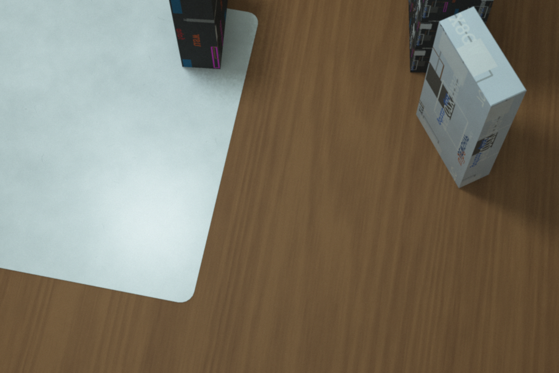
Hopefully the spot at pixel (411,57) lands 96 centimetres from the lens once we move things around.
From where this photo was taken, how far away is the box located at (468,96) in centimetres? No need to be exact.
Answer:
94 centimetres, roughly.
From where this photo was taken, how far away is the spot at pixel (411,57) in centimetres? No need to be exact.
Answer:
I'd estimate 111 centimetres.
